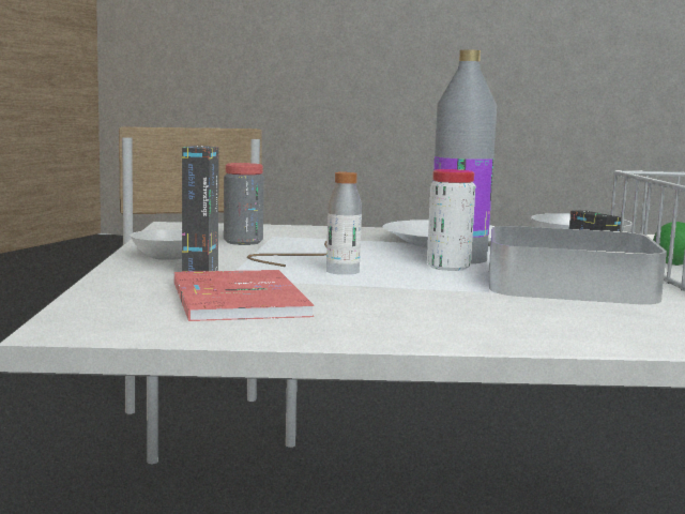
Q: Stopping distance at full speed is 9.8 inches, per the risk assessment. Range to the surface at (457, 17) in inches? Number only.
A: 186.5
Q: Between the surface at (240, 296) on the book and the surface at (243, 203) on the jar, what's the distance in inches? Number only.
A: 16.6
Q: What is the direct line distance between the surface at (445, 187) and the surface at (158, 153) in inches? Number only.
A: 57.7
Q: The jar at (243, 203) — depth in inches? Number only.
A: 54.4
